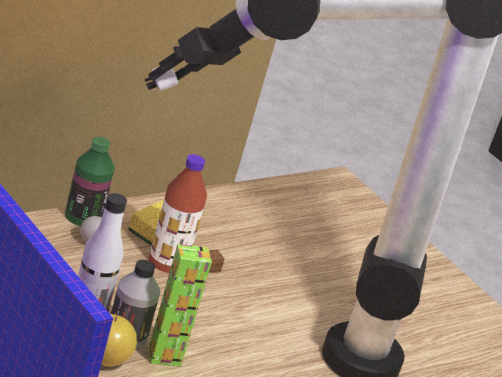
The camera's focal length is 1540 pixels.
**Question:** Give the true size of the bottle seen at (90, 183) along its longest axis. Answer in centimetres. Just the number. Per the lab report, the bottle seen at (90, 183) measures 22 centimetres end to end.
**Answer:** 22

